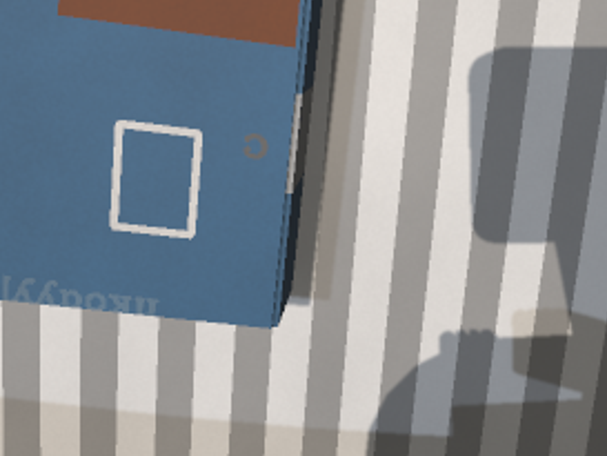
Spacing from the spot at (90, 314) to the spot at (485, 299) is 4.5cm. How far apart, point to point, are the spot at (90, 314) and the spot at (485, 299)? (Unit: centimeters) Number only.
4.5

